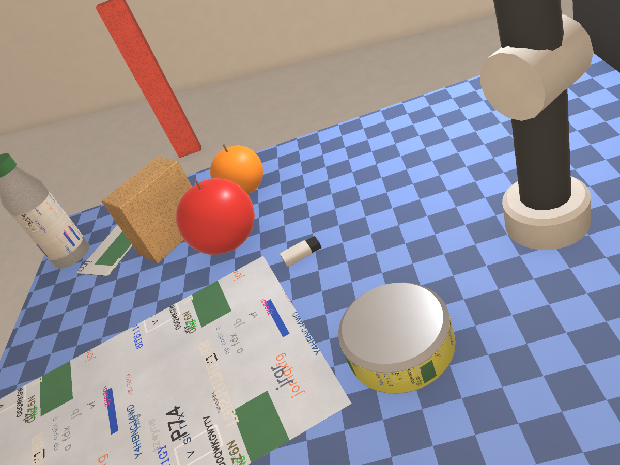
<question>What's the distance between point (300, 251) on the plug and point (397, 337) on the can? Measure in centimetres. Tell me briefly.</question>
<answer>From point (300, 251) on the plug to point (397, 337) on the can it is 17.3 centimetres.</answer>
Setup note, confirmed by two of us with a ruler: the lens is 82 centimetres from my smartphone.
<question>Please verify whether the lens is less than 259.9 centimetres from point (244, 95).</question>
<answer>No</answer>
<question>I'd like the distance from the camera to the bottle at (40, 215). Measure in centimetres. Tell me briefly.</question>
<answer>Seen from the camera, the bottle at (40, 215) lies at a depth of 64.7 centimetres.</answer>
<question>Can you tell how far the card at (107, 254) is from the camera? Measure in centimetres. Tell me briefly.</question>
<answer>The range from the camera to the card at (107, 254) is 68.2 centimetres.</answer>
